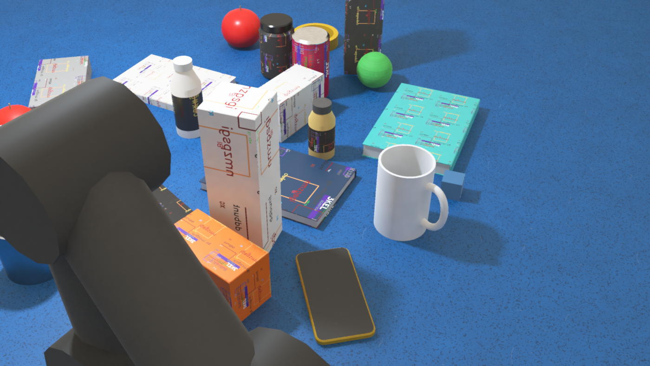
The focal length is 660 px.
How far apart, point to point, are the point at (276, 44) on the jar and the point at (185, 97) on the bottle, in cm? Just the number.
23.4
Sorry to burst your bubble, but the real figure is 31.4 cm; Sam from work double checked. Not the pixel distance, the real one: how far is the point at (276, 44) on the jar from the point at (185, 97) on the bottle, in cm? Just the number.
31.4
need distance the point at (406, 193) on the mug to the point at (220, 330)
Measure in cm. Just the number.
61.9
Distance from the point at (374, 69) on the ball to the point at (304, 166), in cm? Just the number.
37.4
